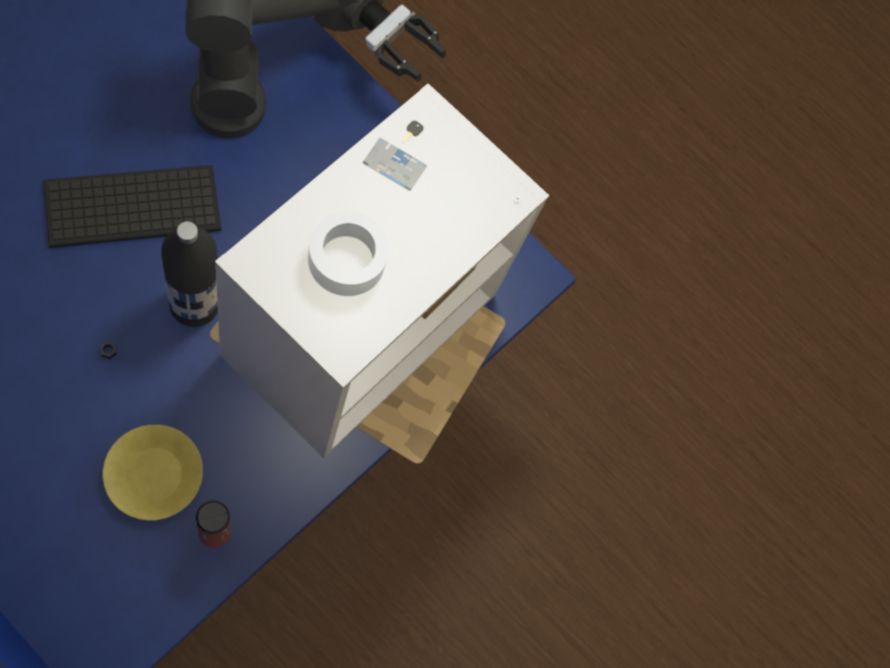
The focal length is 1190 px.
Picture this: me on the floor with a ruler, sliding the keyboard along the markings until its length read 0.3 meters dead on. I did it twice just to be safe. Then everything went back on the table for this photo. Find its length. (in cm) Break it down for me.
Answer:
True size = 30.0 cm (as stated)
Answer: 30.0 cm
